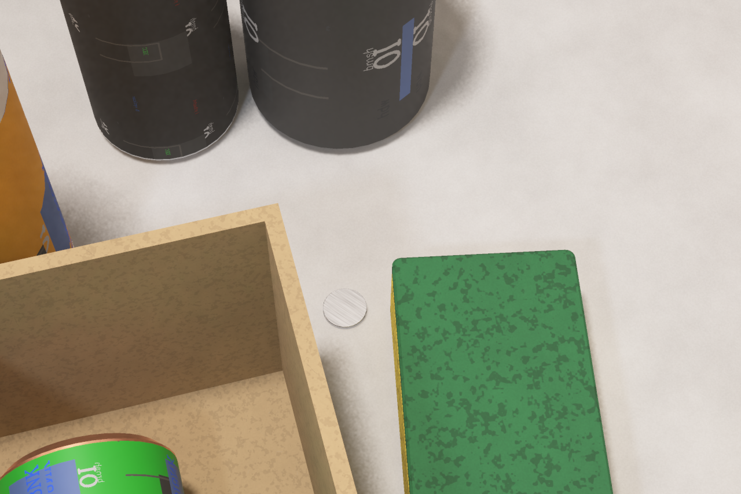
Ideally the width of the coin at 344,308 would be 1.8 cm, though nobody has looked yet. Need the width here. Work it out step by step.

Depth ~ 55.0 cm
Edges: (323, 308), (366, 308)
Apparent size = 366 - 323 = 43 px
Focal length ~ 1320 px
Physical size = depth * apparent size / focal length = 55.0 * 43 / 1320 = 1.8 cm
